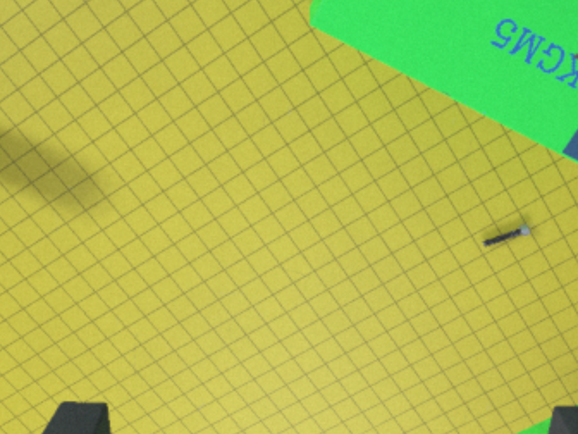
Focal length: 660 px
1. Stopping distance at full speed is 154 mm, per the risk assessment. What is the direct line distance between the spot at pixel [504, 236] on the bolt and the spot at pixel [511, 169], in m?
About 0.027m
